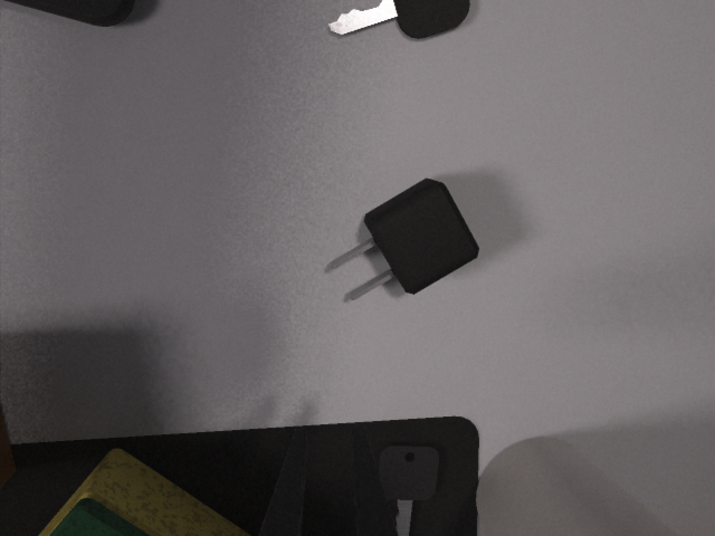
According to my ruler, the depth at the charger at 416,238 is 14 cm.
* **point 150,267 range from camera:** 15.3 cm
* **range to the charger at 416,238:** 14 cm
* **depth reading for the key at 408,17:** 14.2 cm
